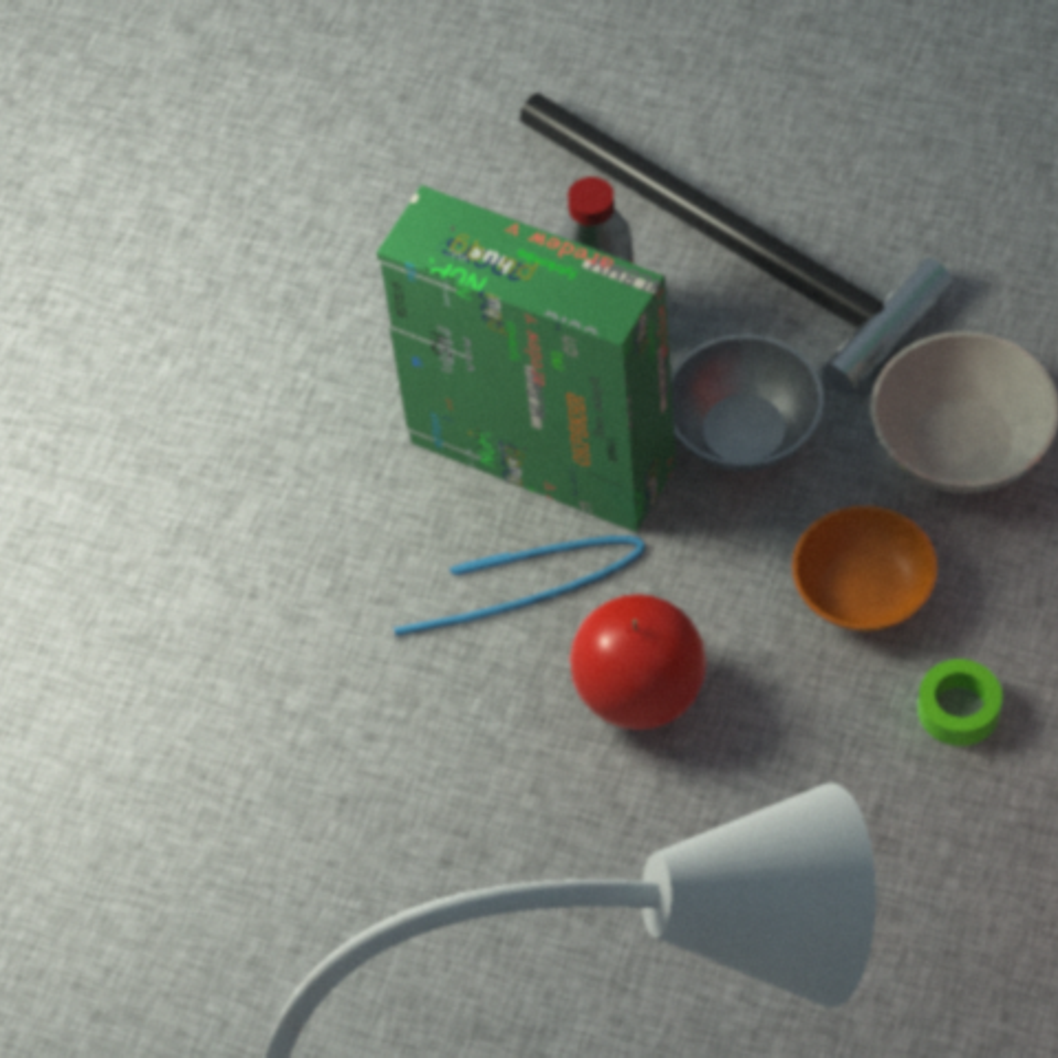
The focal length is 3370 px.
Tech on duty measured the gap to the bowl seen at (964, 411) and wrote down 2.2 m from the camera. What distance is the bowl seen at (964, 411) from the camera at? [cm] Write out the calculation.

Depth ≈ 220.0 cm, as given
There's nothing to calculate: the depth is 220.0 cm.
